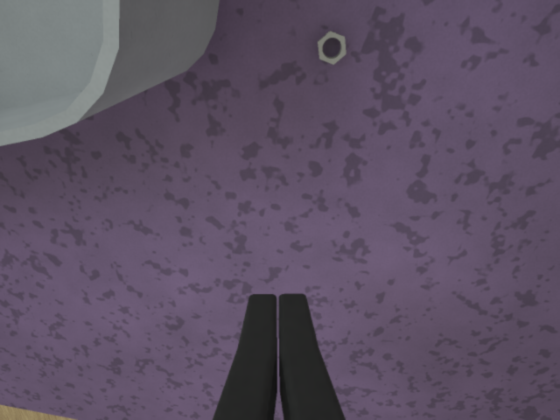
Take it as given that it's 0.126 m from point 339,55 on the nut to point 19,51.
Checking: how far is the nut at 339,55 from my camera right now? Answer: 0.124 m.
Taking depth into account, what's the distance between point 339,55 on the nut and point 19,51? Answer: 0.126 m.
